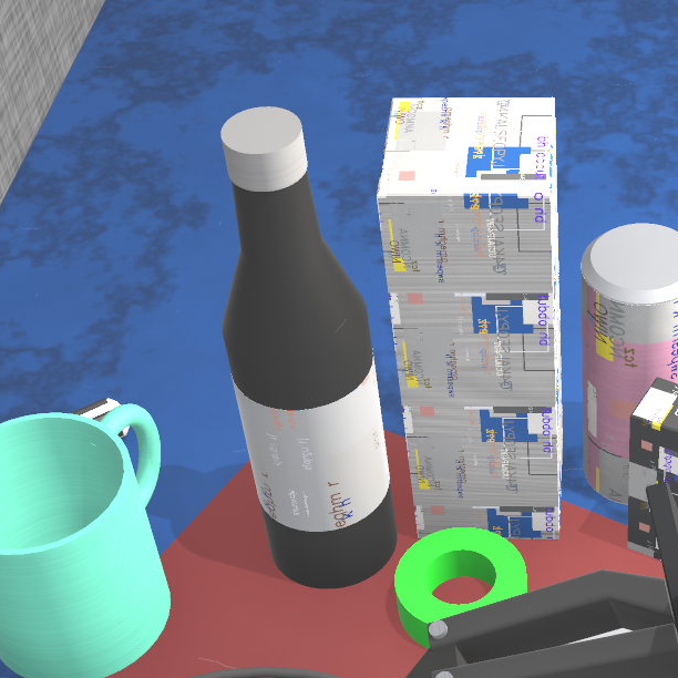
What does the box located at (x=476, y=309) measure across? 69 millimeters.
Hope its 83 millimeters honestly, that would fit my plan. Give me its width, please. 69 millimeters.
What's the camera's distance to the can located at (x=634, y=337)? 718 millimeters.
